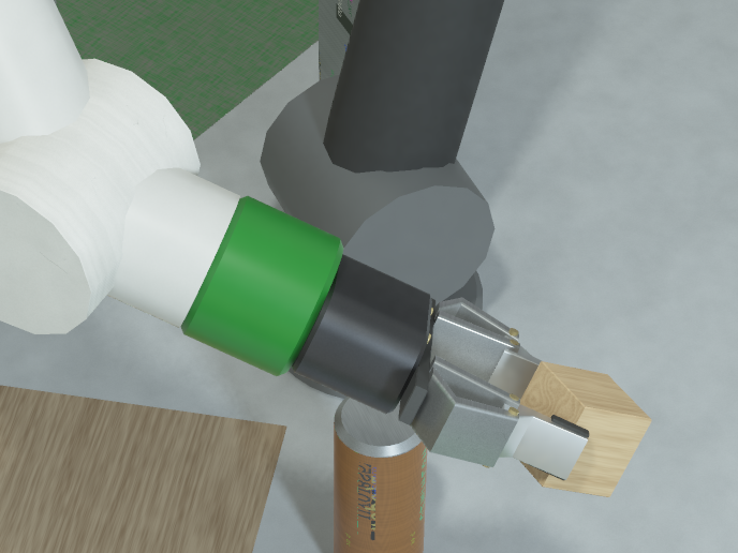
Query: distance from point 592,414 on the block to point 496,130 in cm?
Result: 70 centimeters
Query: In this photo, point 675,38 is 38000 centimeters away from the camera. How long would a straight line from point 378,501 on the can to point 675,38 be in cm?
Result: 58 centimeters
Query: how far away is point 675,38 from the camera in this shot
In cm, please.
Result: I think there's been a mix-up: it looks like 186 centimeters, not 38000 centimeters.
